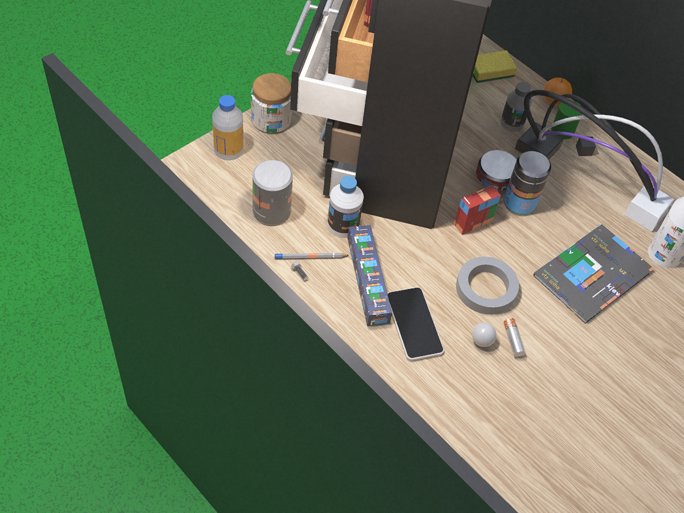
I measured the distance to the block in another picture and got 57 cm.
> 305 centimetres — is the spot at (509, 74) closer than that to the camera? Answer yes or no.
yes
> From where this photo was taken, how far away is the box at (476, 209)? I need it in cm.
174 centimetres
